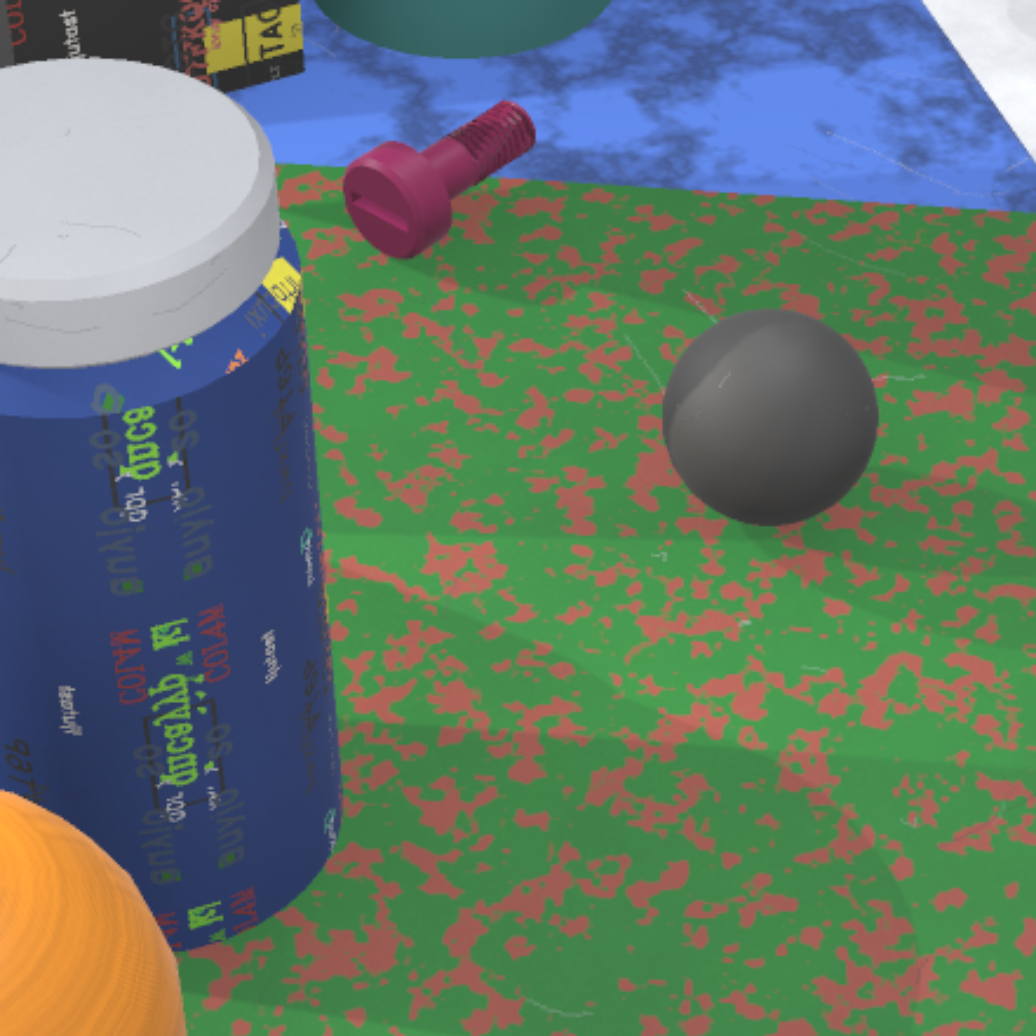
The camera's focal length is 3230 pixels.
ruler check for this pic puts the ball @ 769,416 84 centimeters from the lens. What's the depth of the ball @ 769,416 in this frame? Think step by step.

Depth = 84.0 cm (from the question)
There's nothing to calculate: the depth is 84.0 cm.
